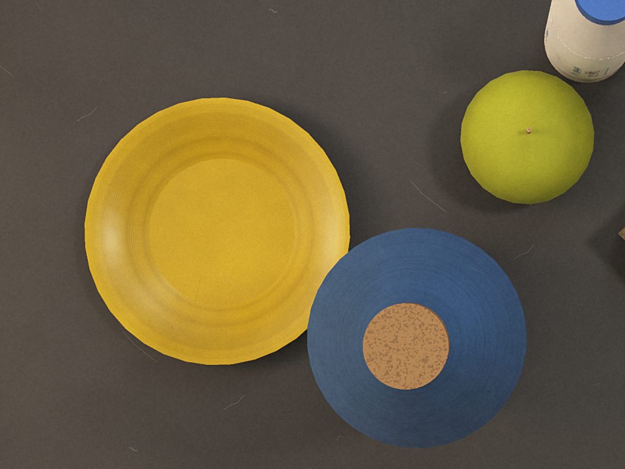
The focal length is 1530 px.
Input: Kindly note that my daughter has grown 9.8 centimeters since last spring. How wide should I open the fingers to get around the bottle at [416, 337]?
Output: About 8.7 centimeters
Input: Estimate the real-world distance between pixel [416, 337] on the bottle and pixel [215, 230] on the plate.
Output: About 33.5 centimeters
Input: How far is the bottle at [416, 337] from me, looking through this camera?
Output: About 53.1 centimeters
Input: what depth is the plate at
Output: About 84.5 centimeters
